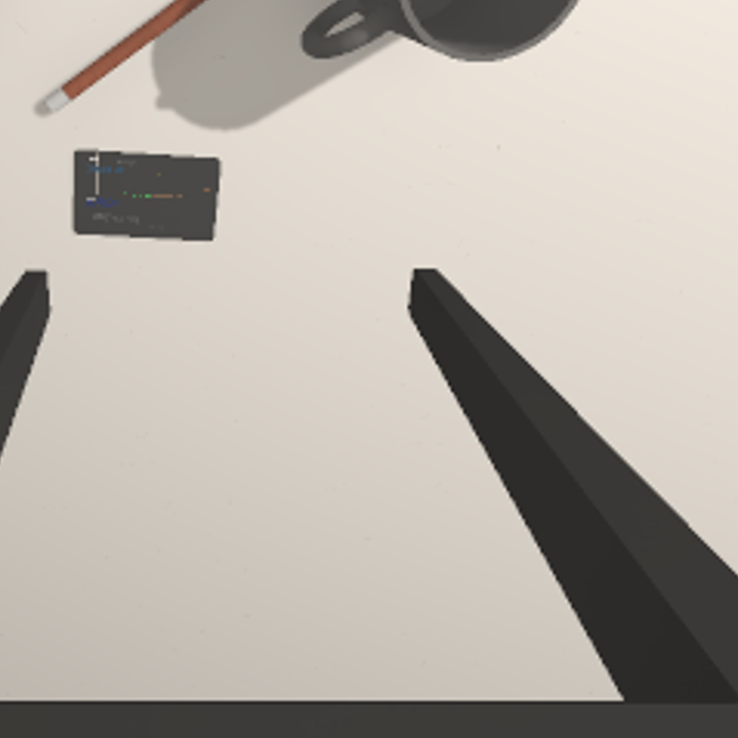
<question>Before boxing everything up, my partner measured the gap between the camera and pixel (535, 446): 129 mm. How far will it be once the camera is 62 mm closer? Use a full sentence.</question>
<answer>Going by the figure you gave, it's 67 mm.</answer>
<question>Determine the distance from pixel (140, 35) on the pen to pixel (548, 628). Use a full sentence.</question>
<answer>Going straight from pixel (140, 35) on the pen to pixel (548, 628) covers 579 mm.</answer>
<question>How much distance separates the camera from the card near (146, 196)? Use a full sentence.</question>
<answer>The camera is separated from the card near (146, 196) by 349 mm.</answer>
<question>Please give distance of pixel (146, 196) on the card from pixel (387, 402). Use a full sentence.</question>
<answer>Measured in 3D, the distance from pixel (146, 196) on the card to pixel (387, 402) is 224 mm.</answer>
